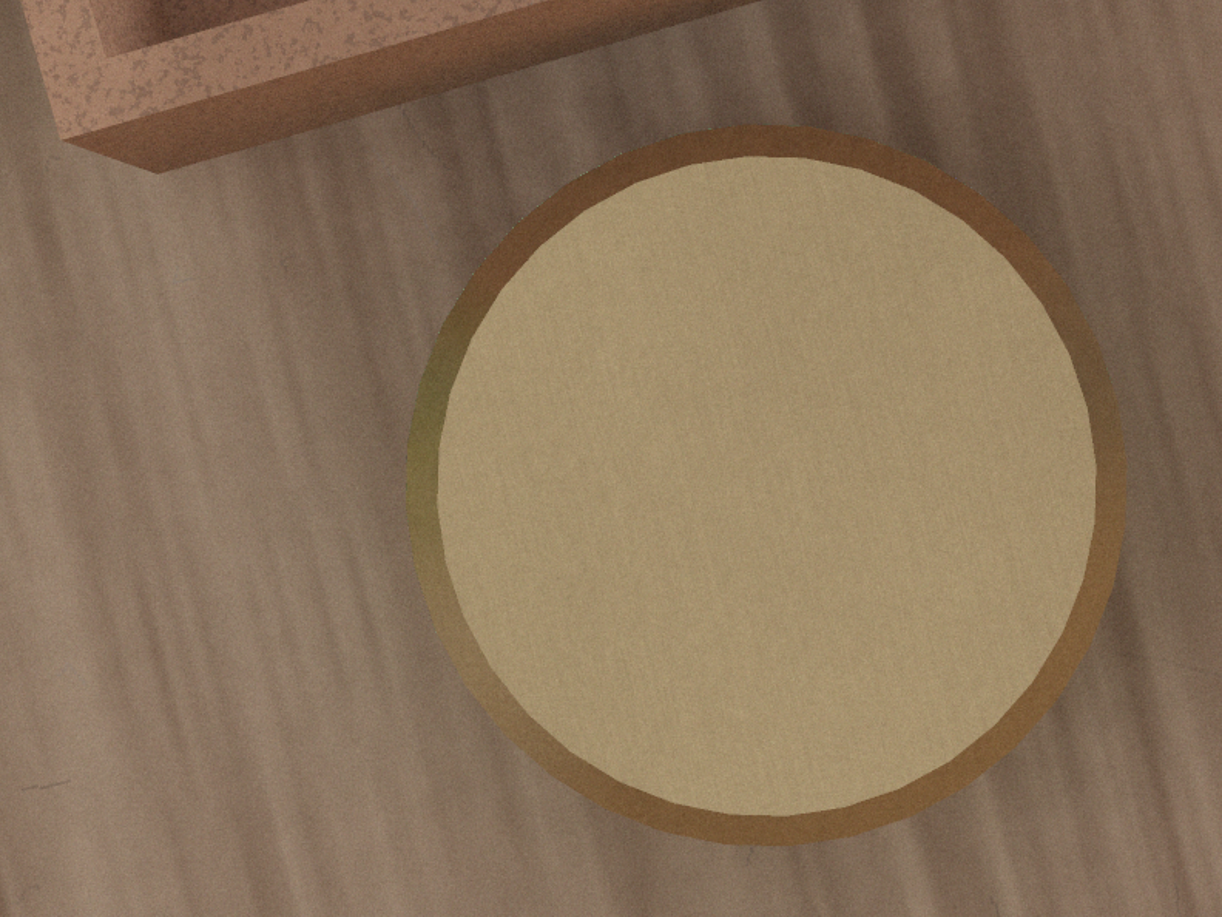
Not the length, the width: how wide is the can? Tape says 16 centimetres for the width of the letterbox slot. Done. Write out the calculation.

Depth ≈ 47.2 cm
Opposite edges: (406, 484), (1125, 484)
Span in pixels = 1125 - 406 = 719 px
Focal length ≈ 4030 px
Actual span = depth * span in pixels / focal length = 47.2 * 719 / 4030 = 8.4 cm
